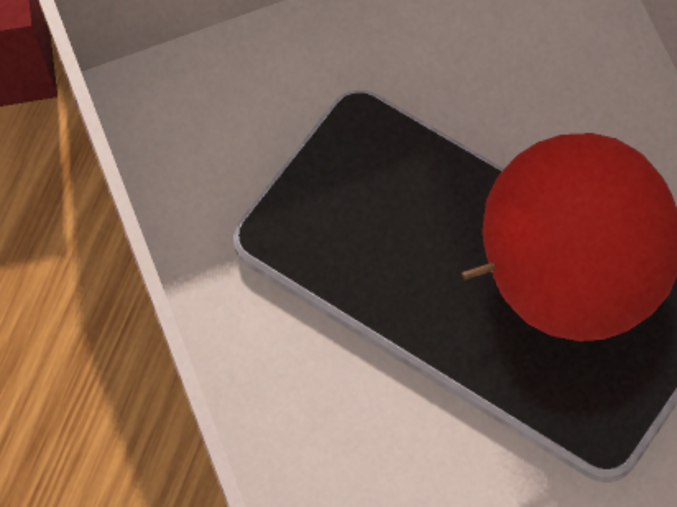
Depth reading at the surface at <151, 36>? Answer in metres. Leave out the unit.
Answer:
0.865
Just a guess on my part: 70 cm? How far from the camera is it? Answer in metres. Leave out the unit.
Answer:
0.865
